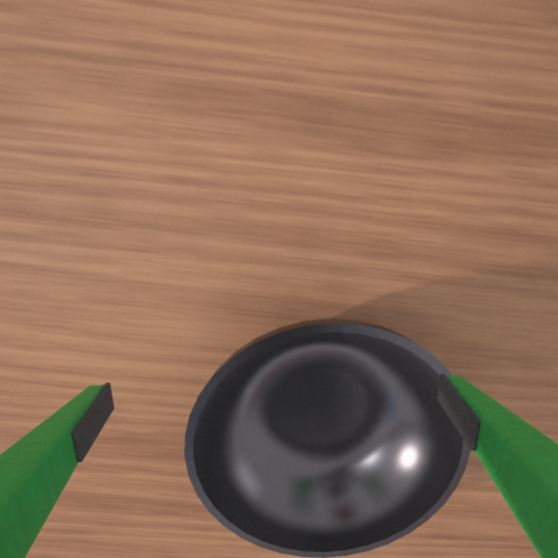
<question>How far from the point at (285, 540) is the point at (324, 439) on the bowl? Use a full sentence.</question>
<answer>In the real scene, the point at (324, 439) on the bowl and the point at (285, 540) are separated by 0.04 metres, point to point.</answer>
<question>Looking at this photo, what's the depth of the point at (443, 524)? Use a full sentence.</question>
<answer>The camera sees the point at (443, 524) at a depth of 0.193 metres.</answer>
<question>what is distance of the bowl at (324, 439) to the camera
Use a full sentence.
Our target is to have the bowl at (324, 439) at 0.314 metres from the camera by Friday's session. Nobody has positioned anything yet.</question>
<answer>The z-distance from the camera to the bowl at (324, 439) is 0.171 metres.</answer>
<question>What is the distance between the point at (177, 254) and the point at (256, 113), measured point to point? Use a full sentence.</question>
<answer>A straight line from the point at (177, 254) to the point at (256, 113) would be 0.056 metres long.</answer>
